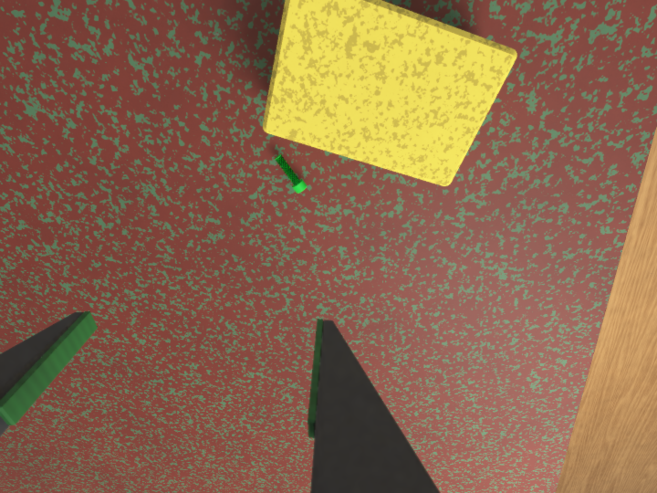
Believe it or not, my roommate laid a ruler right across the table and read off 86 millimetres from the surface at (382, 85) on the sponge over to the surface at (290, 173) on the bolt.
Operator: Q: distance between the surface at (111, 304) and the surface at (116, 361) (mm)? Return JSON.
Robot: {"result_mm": 80}
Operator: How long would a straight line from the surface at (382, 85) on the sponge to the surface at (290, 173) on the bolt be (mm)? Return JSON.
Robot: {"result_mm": 86}
